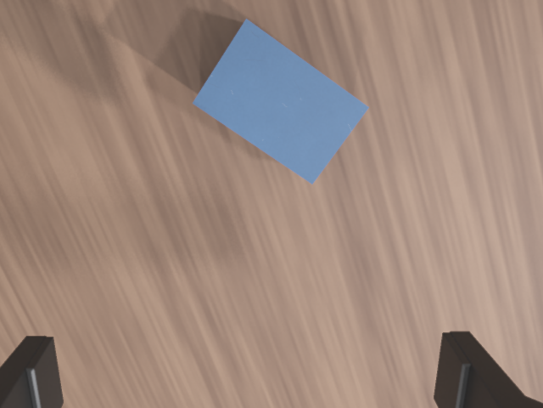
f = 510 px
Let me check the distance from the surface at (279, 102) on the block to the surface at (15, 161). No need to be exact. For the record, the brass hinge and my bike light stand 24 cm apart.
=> around 12 cm
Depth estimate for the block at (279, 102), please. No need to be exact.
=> around 18 cm
